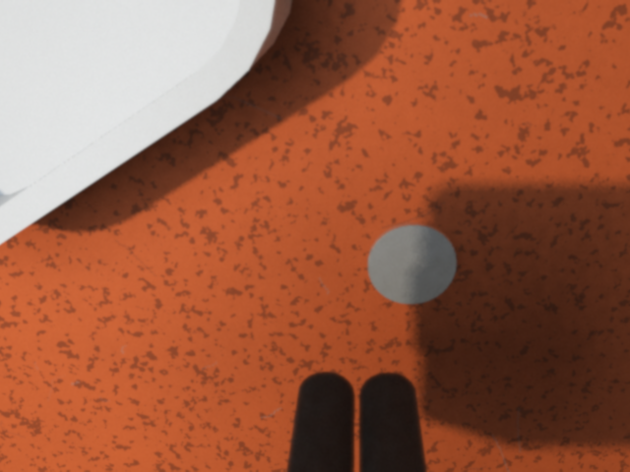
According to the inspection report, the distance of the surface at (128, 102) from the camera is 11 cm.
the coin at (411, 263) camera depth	12.2 cm
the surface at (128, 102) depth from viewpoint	11 cm
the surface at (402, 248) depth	12 cm
